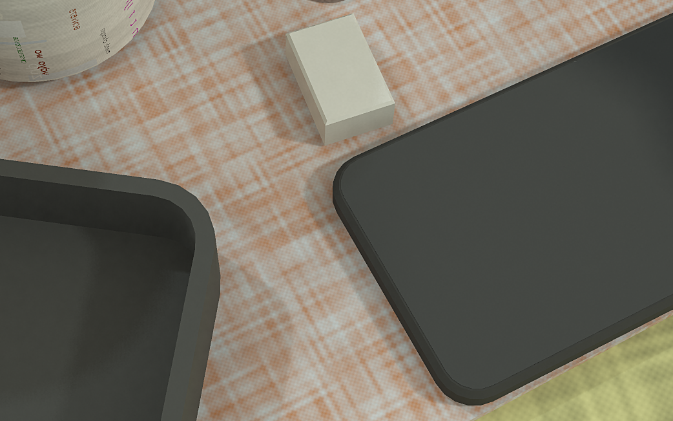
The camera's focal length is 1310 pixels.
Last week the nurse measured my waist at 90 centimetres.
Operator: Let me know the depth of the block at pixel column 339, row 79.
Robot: 34.4 centimetres.
